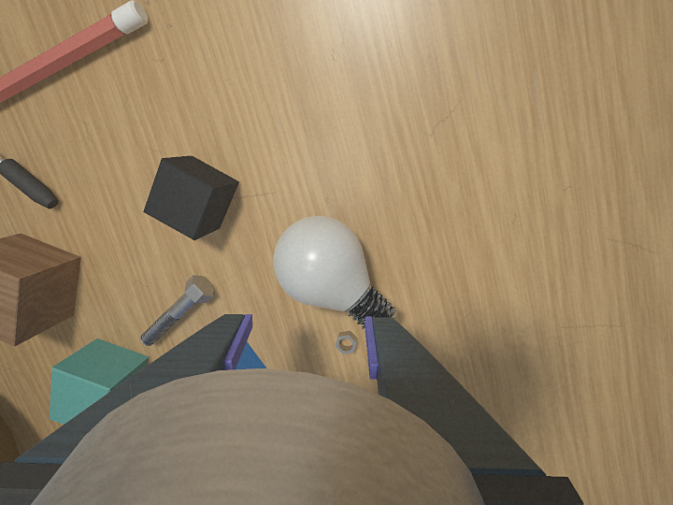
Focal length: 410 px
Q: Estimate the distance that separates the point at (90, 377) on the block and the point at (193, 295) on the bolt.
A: That's roughly 6.7 centimeters.
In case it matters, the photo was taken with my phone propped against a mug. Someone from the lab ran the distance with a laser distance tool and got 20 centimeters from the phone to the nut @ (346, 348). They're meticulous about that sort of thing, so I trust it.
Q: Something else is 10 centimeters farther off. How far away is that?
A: That comes to 30 centimeters.
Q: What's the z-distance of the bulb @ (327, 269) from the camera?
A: The camera is 15.4 centimeters from the bulb @ (327, 269).
